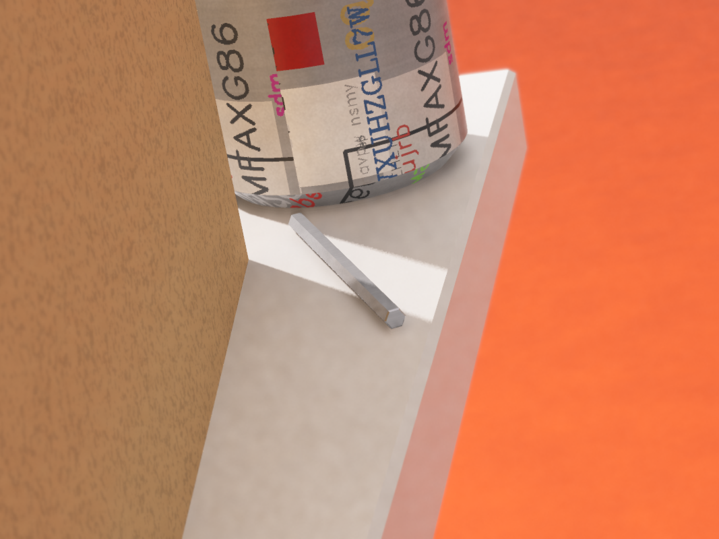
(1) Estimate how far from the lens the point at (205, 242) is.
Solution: That's 455 mm.
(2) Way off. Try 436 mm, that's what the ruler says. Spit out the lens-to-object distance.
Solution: From what you told me, 436 mm.
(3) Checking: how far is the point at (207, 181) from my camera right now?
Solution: That's 451 mm.
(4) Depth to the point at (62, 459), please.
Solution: That's 285 mm.
